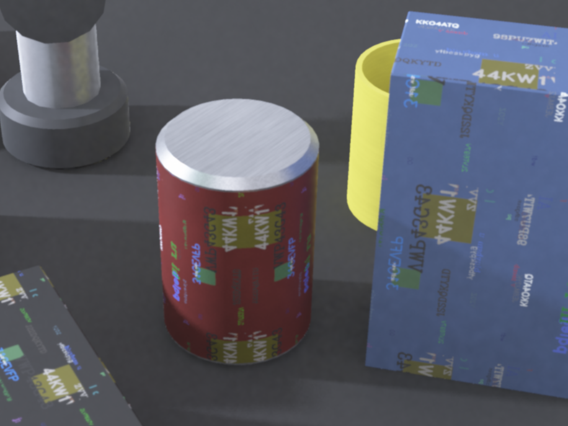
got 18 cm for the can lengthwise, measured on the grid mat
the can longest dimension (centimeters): 18
